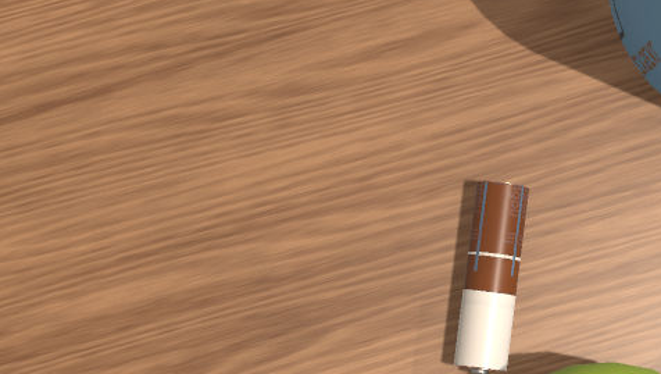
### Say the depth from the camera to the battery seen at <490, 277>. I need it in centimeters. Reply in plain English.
Relative to the camera, the battery seen at <490, 277> sits at a depth of 50.1cm.

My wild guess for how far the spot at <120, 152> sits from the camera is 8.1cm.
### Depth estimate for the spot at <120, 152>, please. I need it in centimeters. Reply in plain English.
The camera is separated from the spot at <120, 152> by 51.8cm.

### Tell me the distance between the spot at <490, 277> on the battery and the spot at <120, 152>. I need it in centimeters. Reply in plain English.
The segment joining the spot at <490, 277> on the battery and the spot at <120, 152> has a length of 10.7cm.

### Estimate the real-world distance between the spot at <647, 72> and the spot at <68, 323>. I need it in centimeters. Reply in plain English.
Between the spot at <647, 72> and the spot at <68, 323>, the distance is 17.1cm.

